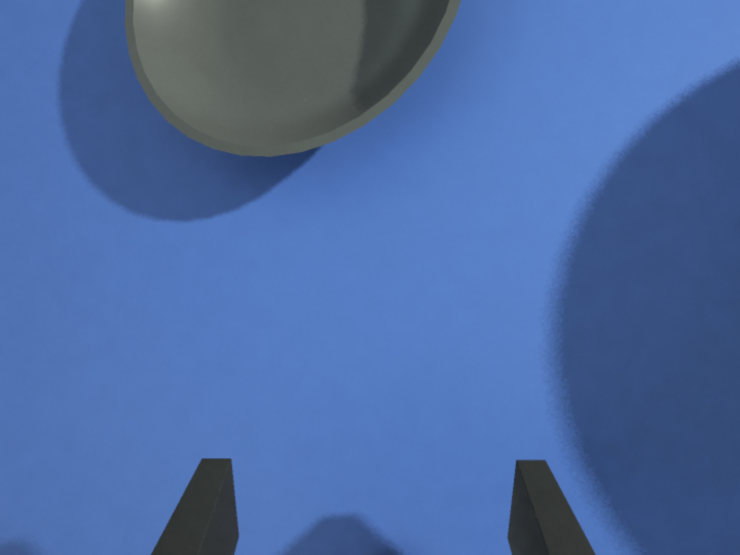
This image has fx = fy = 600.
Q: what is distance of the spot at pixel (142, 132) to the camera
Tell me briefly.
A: 20.4 cm or so.
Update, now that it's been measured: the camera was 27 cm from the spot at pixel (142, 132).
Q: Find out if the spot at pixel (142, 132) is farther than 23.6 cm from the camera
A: yes
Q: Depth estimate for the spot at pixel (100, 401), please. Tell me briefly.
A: That's 25.9 cm.
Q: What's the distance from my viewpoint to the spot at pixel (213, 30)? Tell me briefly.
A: Depth: 25.8 cm.
